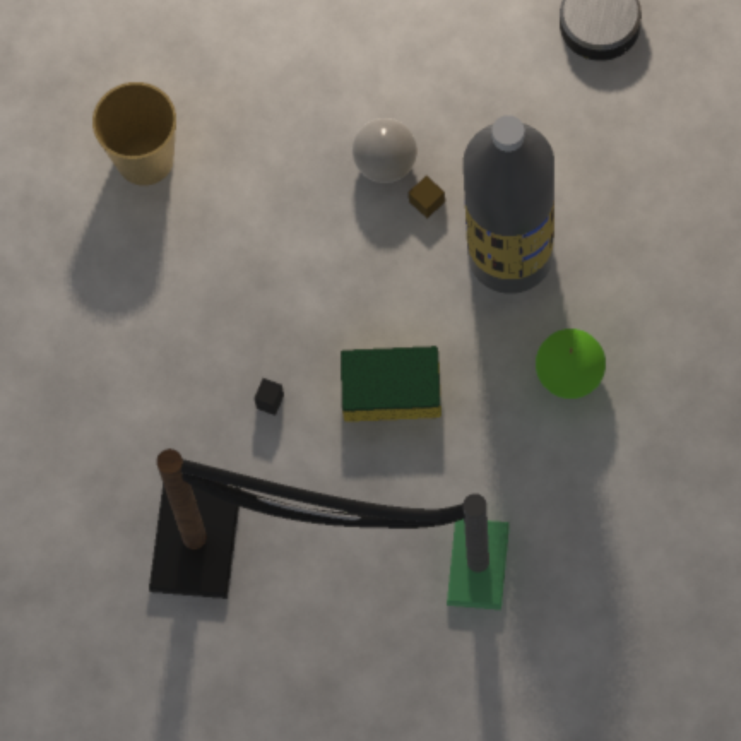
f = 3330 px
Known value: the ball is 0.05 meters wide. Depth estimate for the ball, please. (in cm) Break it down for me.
Actual size ≈ 5.0 cm (your figure)
Endpoints: (353, 150), (416, 150)
Size in the image = 416 - 353 = 63 px
Distance from the camera = focal length · actual size / size in the image = 3330 · 5.0 / 63 = 264.3 cm
